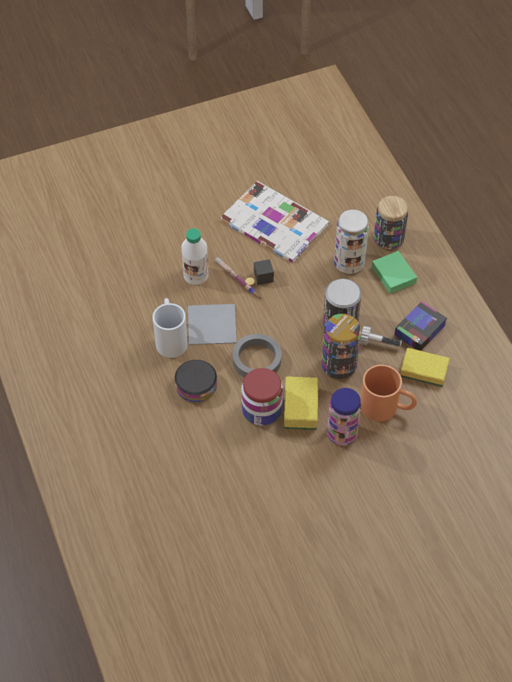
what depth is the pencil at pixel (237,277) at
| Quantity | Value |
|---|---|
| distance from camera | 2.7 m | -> 2.7 m
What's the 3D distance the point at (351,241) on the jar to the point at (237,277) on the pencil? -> 0.27 m
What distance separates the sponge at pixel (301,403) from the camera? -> 2.48 m
